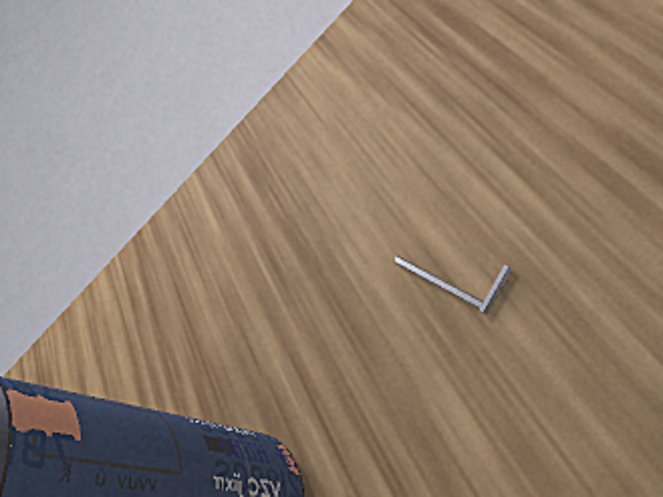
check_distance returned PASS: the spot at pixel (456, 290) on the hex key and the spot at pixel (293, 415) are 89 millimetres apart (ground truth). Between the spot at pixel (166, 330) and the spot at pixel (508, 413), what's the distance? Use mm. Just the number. 200
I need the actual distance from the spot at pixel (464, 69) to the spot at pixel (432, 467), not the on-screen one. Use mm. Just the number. 172
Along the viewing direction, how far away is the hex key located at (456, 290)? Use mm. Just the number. 250
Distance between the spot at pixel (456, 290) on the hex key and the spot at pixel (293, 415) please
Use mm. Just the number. 89
